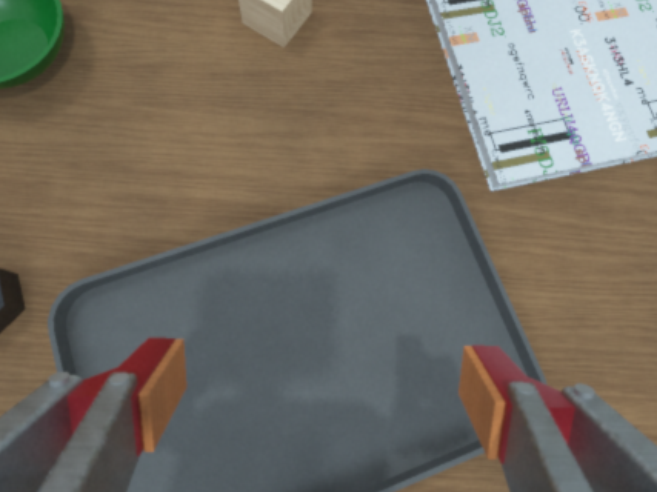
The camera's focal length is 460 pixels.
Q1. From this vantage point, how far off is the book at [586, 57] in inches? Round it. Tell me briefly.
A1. The camera sees the book at [586, 57] at a depth of 12 in.

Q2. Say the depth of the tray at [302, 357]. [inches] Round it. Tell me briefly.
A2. Along the camera's viewing axis, the tray at [302, 357] is 11 in out.

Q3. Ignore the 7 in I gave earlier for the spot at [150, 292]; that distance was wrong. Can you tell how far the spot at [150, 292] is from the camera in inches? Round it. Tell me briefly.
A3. The spot at [150, 292] has a depth from the camera of 11 in.

